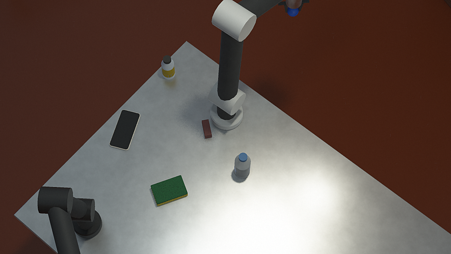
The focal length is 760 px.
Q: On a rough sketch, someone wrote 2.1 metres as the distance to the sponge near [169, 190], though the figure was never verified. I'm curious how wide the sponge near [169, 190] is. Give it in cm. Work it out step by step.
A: Depth ≈ 266.4 cm
Endpoints: (165, 180), (172, 200)
Apparent size = √((172 − 165)² + (200 − 180)²) = 21 px
True size = depth × apparent size ÷ focal length = 266.4 × 21 ÷ 760 = 7.4 cm
